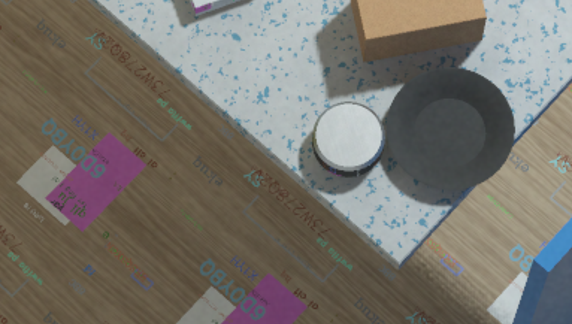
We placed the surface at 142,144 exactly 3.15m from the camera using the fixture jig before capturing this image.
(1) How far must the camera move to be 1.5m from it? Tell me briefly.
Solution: That would be 1.65m.
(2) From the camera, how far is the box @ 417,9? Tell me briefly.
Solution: The depth of the box @ 417,9 is 2.54m.
